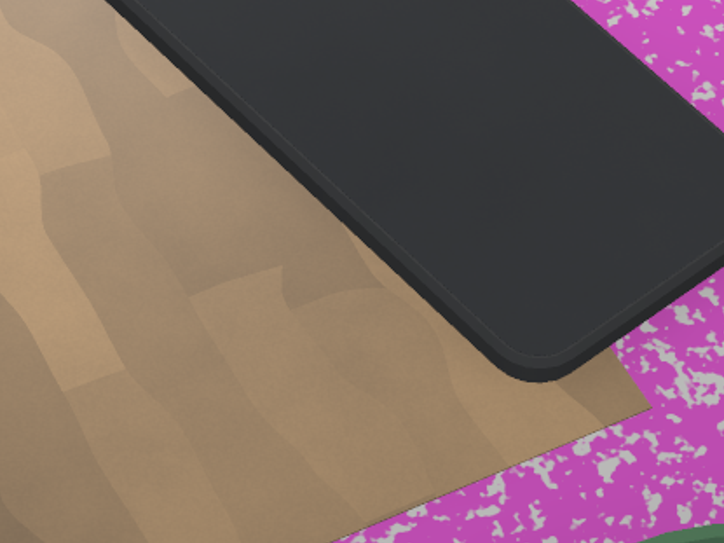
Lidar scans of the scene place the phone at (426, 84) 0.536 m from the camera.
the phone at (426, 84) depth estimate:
0.536 m
